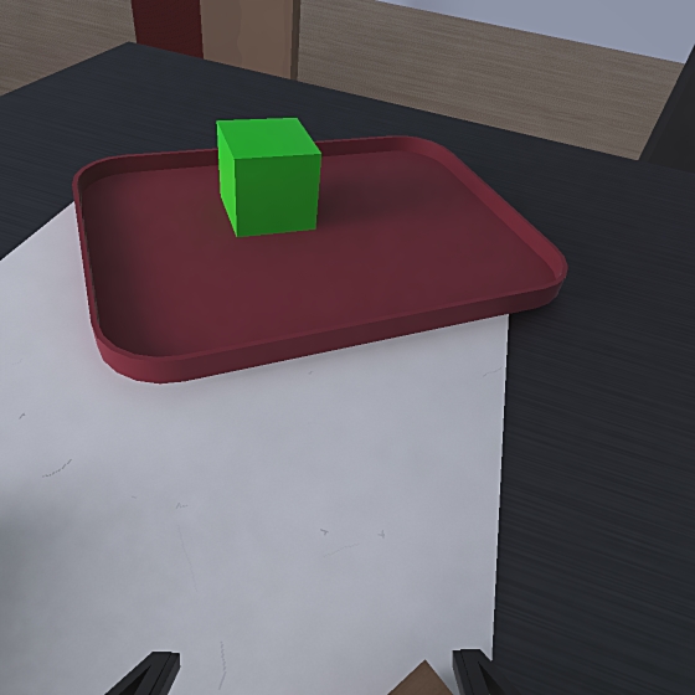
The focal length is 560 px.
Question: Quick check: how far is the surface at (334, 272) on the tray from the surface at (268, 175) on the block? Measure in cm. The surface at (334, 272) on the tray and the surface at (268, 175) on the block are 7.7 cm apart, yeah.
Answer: 7.7 cm

